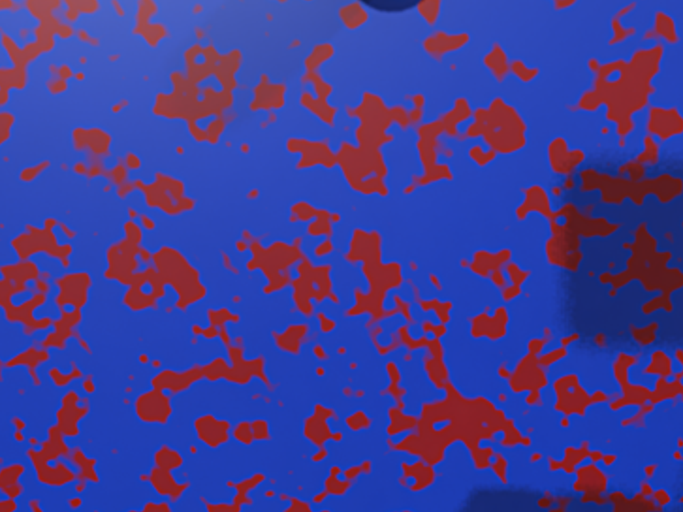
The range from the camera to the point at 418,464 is 273 millimeters.
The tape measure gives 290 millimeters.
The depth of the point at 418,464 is 290 millimeters.
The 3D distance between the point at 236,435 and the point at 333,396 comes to 29 millimeters.
